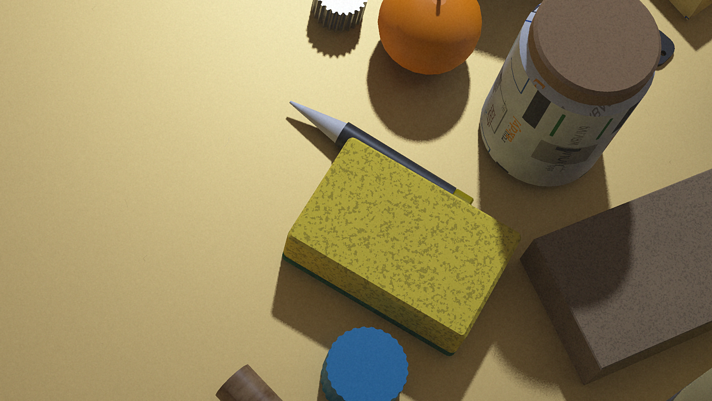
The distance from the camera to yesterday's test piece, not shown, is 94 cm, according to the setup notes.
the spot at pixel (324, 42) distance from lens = 88.6 cm
